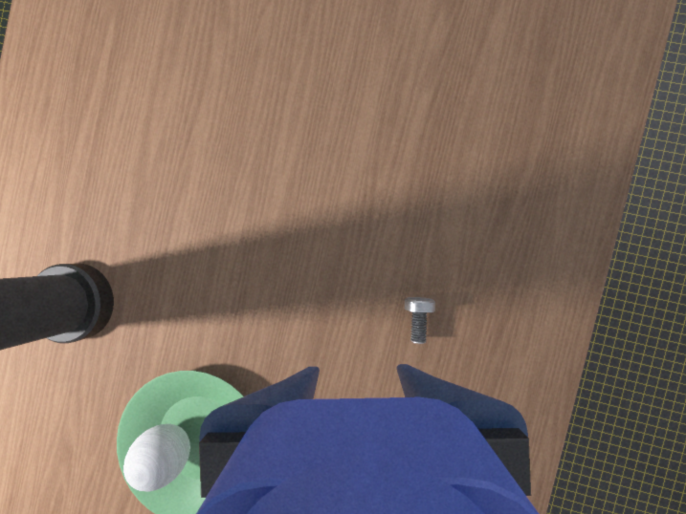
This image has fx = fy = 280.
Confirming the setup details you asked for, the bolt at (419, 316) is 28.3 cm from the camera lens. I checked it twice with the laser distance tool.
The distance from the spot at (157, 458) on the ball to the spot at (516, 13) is 57 cm.
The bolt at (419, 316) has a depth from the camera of 28.3 cm.
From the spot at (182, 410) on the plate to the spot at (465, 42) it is 50.7 cm.
